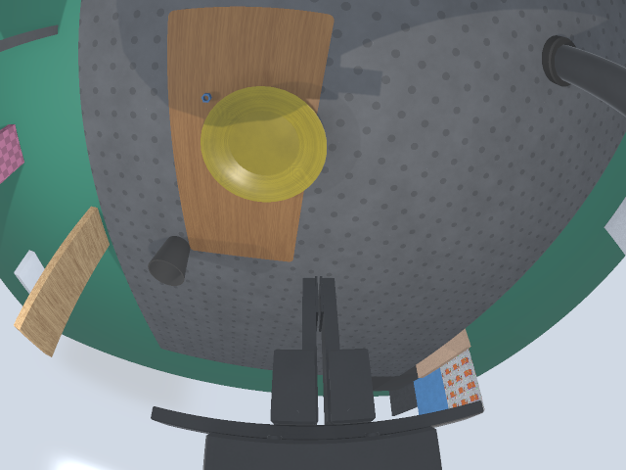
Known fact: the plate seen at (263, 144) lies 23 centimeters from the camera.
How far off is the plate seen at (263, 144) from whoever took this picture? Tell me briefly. In camera coordinates, the plate seen at (263, 144) has a depth of 23 centimeters.
